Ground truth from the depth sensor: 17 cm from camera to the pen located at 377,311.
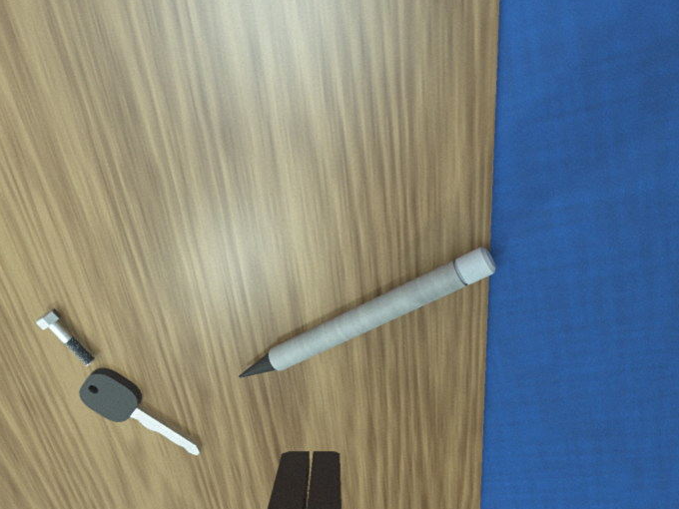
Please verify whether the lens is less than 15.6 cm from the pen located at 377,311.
No
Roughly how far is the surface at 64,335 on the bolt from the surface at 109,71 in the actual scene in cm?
10.6 cm
